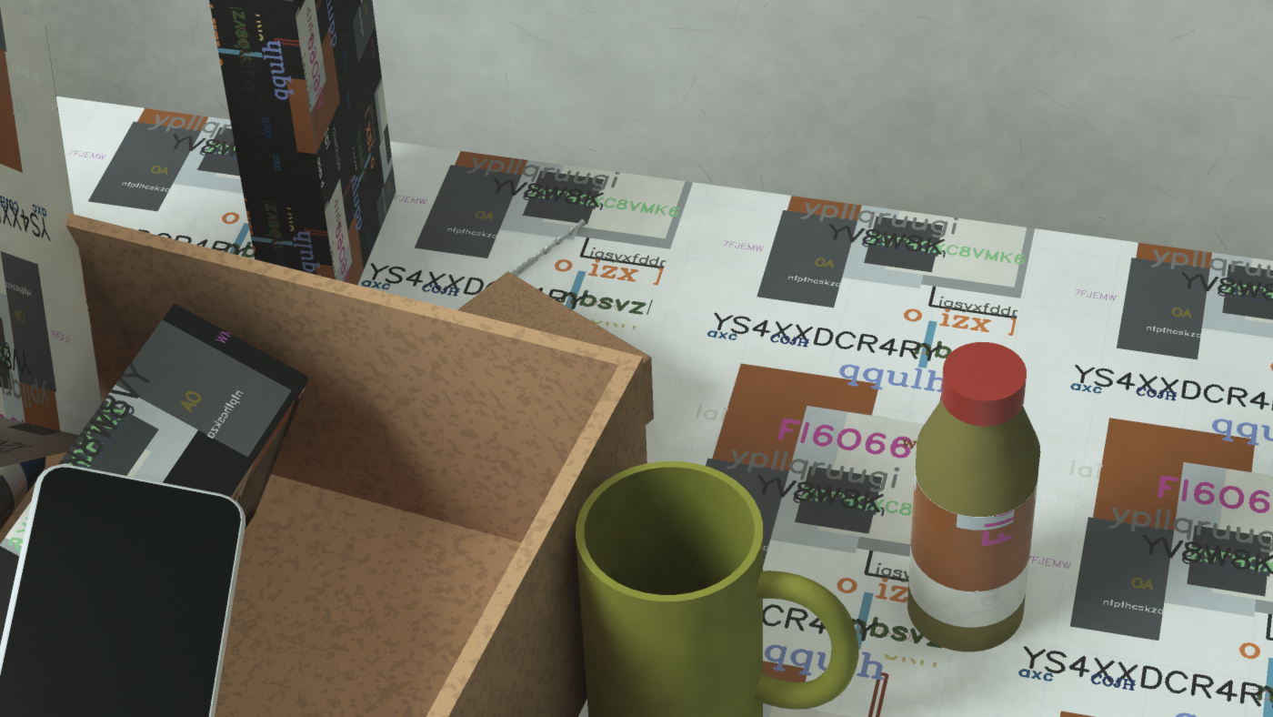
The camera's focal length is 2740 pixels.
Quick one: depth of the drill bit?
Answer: The camera depth at the drill bit is 1231 mm.
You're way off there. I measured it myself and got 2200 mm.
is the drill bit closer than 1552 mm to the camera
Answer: no
